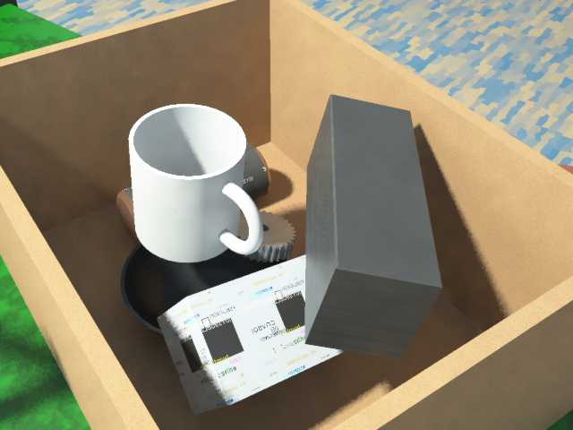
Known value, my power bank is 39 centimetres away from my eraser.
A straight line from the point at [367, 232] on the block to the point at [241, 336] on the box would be 10.5 centimetres long.
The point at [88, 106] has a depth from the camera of 57.2 centimetres.
